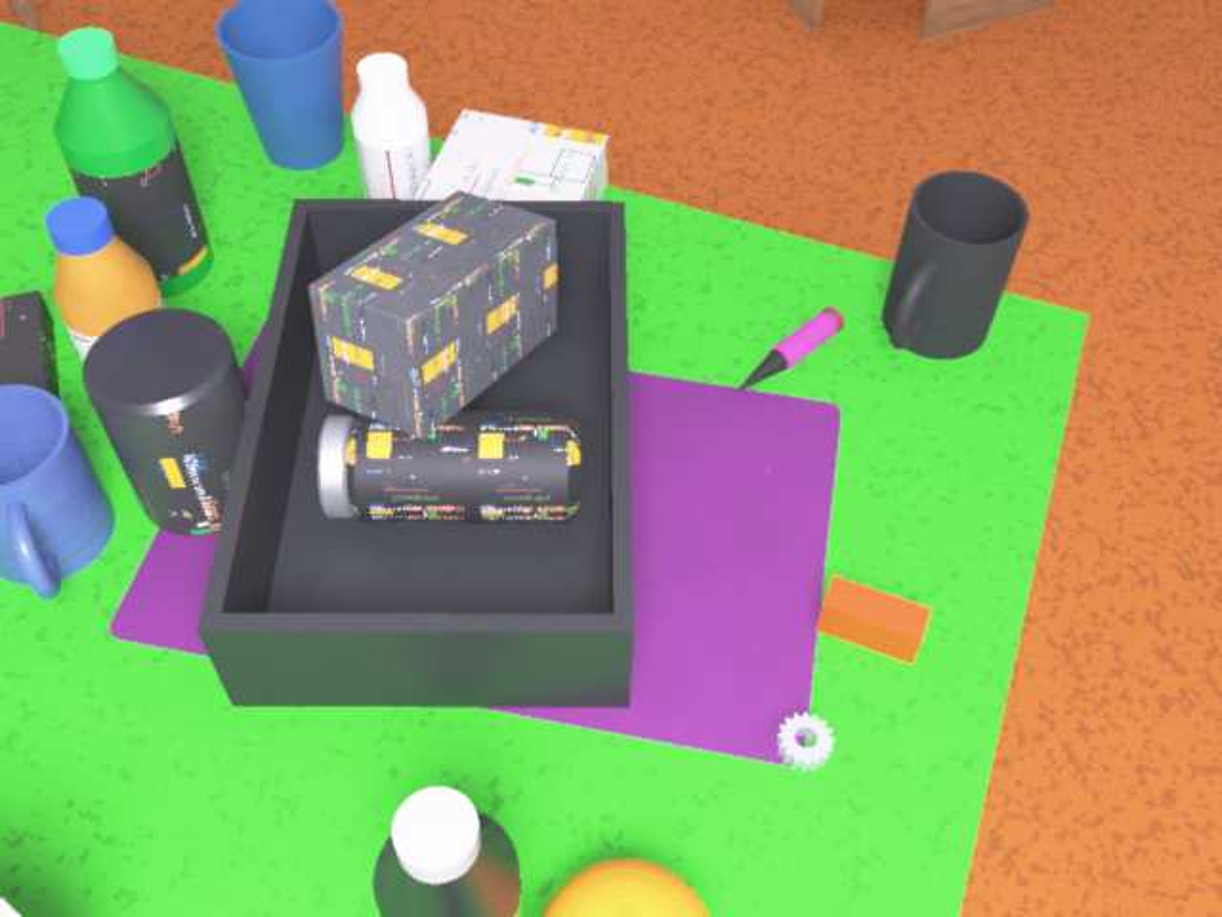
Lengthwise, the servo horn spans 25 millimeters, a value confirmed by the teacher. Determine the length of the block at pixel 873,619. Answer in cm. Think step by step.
Distance from the camera ≈ 64.3 cm
Edge pixels: (823, 602), (923, 636)
Apparent span = √((923 - 823)² + (636 - 602)²) = 106 px
Focal length ≈ 1260 px
True span = distance from the camera · apparent span / focal length = 64.3 · 106 / 1260 = 5.4 cm
